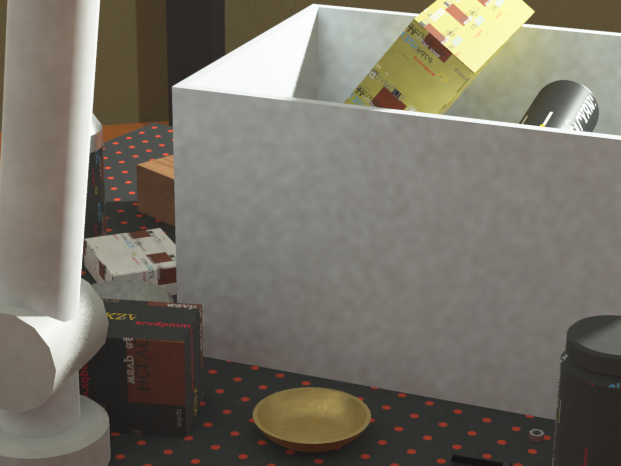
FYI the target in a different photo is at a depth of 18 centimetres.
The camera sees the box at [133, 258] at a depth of 133 centimetres.
